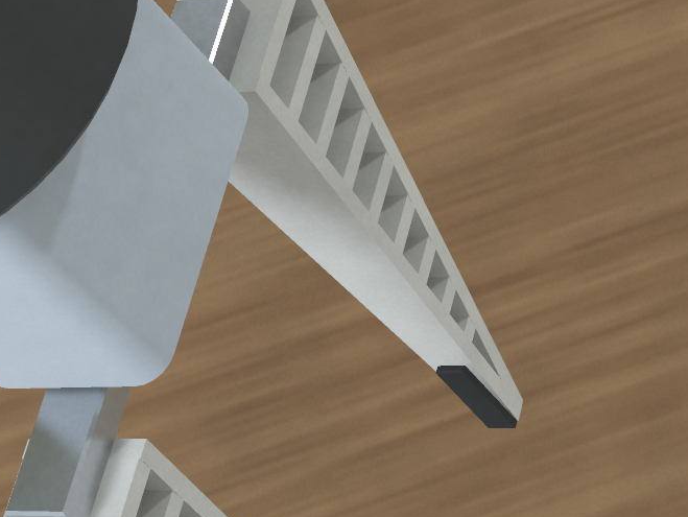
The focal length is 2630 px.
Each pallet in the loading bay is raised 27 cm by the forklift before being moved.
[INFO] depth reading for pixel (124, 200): 37 cm
